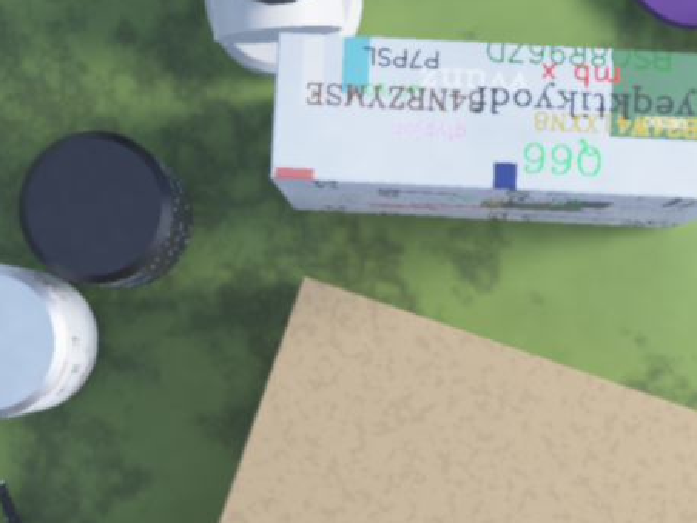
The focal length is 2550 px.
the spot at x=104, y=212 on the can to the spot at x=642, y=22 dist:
29 cm.
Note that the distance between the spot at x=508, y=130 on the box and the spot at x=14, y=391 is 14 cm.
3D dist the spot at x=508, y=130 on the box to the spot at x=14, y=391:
14 cm.
